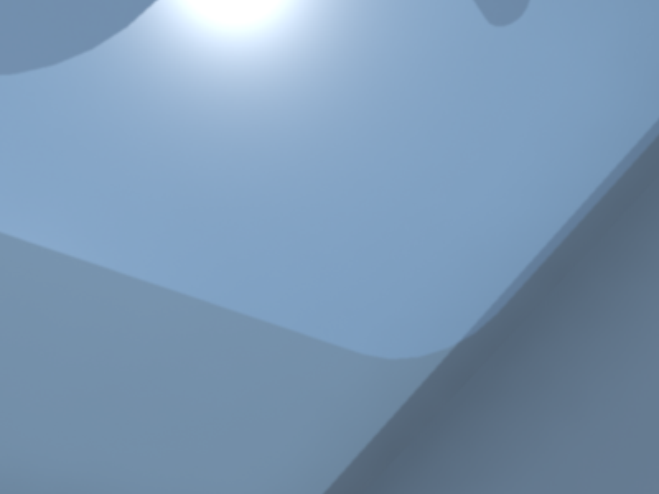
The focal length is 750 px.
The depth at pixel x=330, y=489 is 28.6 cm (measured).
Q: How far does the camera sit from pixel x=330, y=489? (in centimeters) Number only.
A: 28.6
